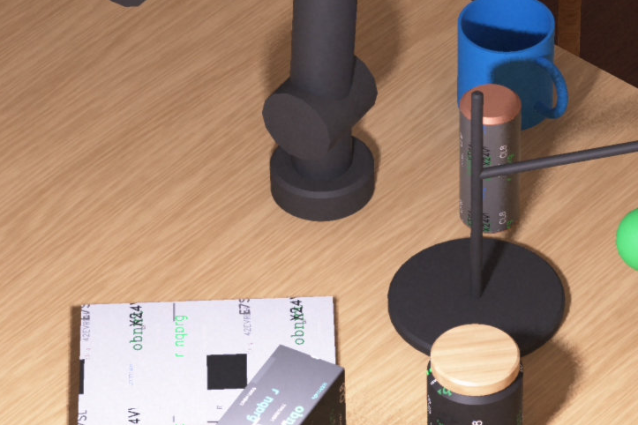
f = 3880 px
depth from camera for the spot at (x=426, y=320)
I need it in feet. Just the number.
10.8
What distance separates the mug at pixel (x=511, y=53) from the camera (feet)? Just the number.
11.3
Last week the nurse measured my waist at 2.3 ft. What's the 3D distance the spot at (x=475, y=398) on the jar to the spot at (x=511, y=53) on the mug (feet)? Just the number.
1.4
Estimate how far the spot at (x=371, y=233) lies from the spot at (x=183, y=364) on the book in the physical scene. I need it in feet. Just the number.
0.8
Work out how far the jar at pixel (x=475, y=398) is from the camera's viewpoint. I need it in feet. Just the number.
10.3
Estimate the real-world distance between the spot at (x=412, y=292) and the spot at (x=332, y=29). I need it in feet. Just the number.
0.8
